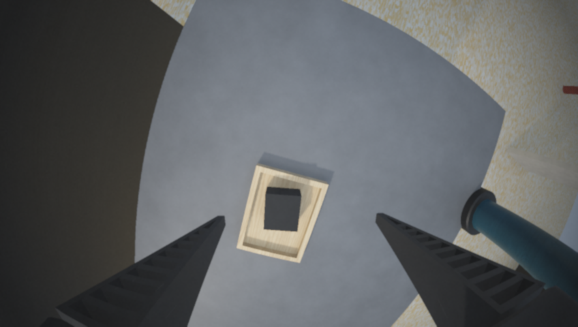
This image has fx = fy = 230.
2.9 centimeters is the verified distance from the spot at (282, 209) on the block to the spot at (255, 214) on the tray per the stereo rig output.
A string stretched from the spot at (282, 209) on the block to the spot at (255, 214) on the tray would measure 2.9 centimeters.
